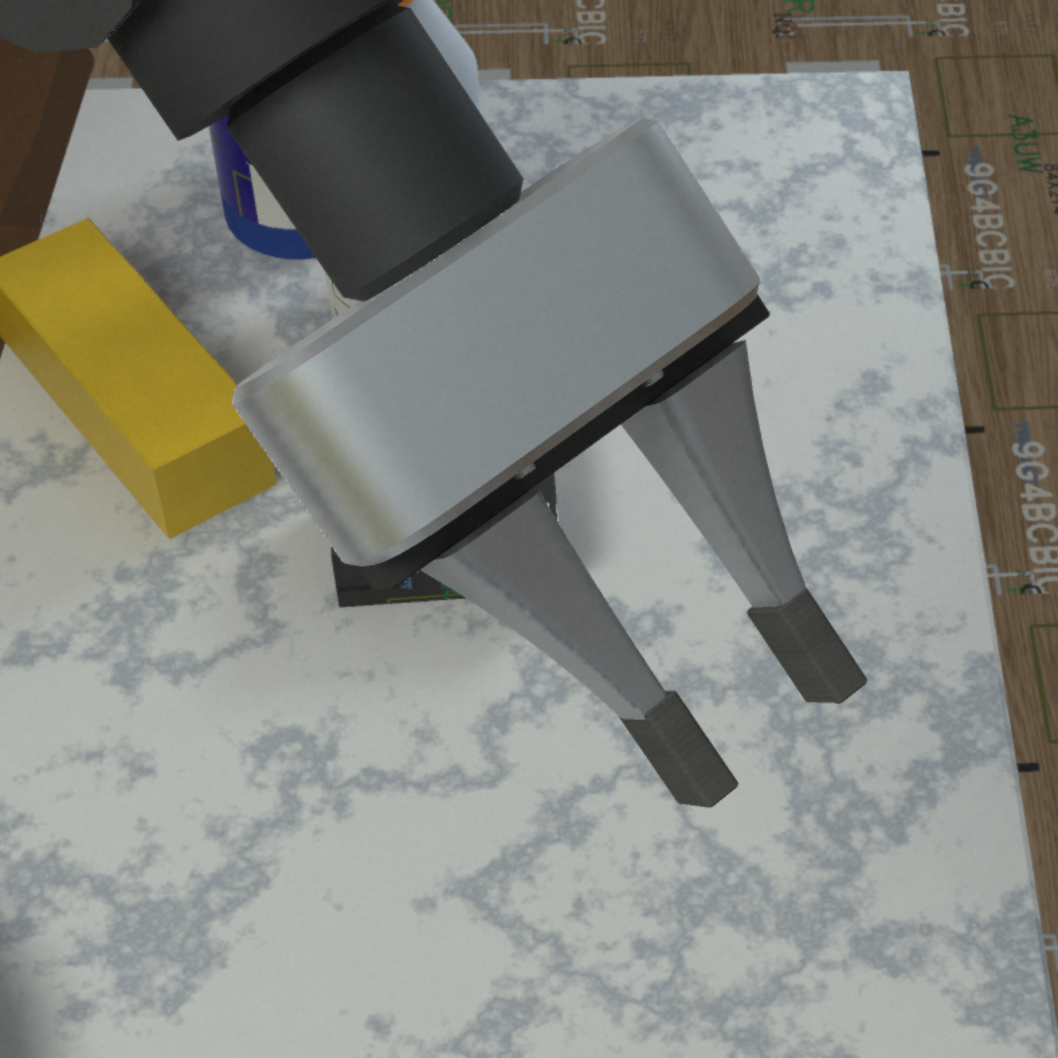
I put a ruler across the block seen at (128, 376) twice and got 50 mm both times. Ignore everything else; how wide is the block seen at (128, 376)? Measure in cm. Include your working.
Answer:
Real span ≈ 5.0 cm (given)
So the width is 5.0 cm.
